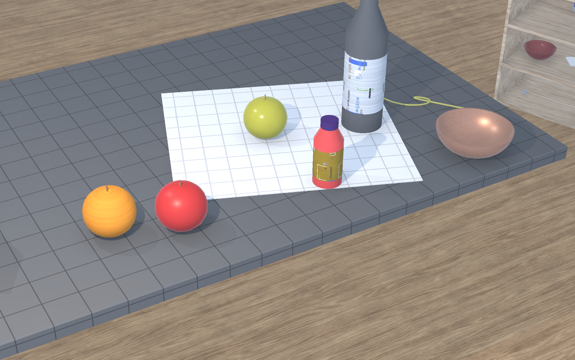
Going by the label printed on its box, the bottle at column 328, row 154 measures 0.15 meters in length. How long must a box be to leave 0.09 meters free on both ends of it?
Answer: It works out to 0.33 meters.
